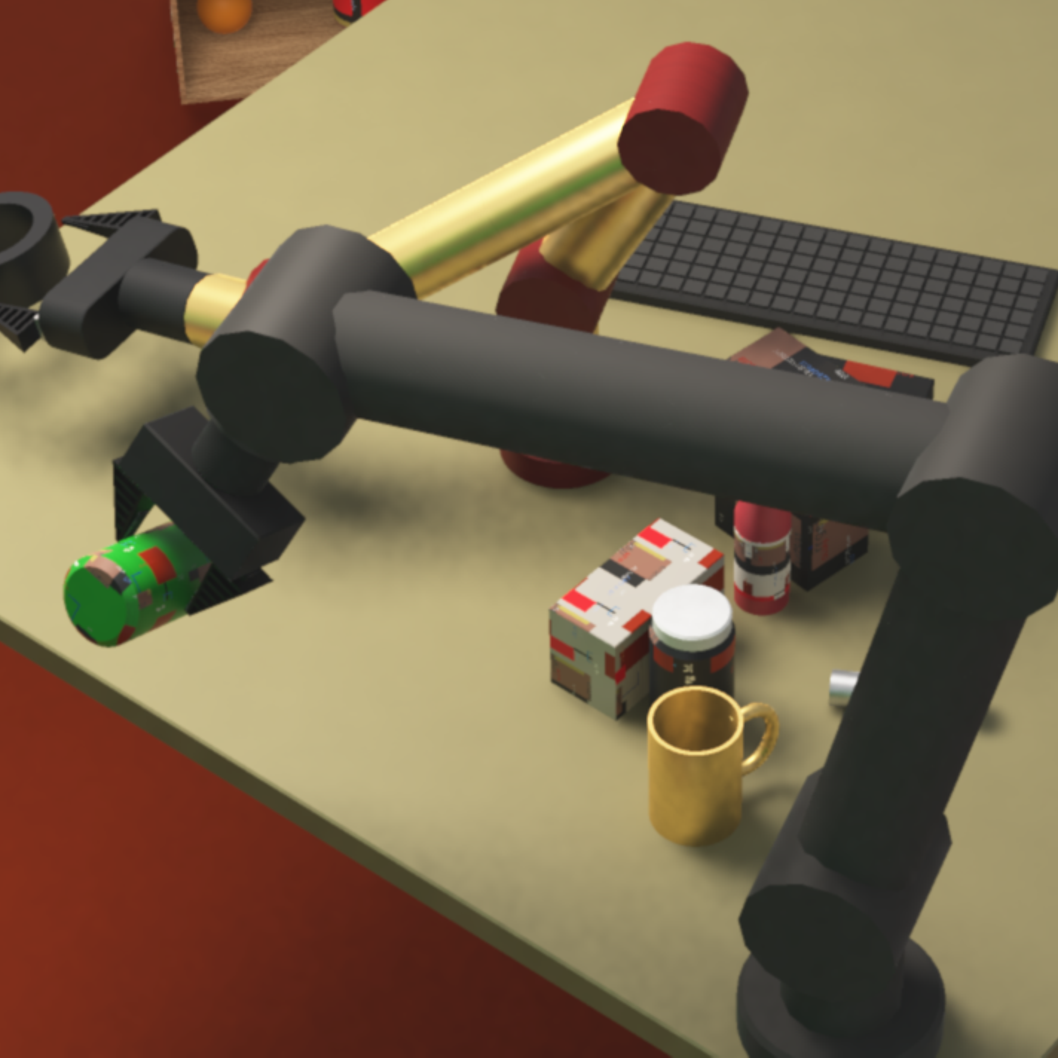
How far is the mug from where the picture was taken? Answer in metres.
approximately 2.63m

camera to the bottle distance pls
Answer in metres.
approximately 2.82m

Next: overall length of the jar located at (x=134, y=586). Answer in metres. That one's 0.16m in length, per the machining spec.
0.16m

